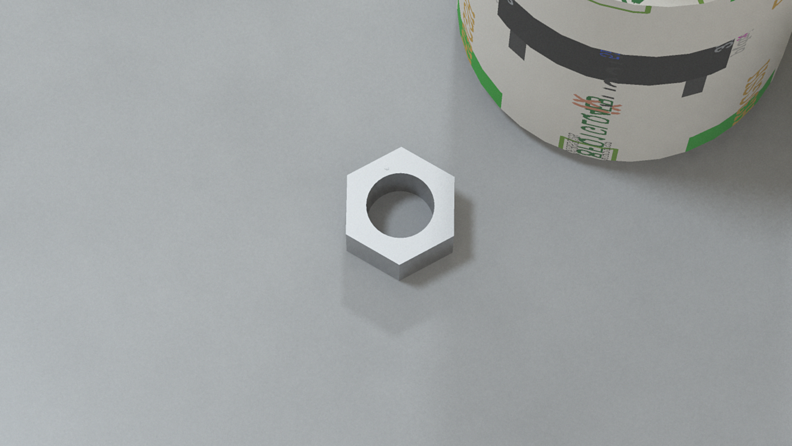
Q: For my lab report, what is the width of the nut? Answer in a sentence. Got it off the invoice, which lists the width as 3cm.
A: The physical width of the nut comes out to 3cm.
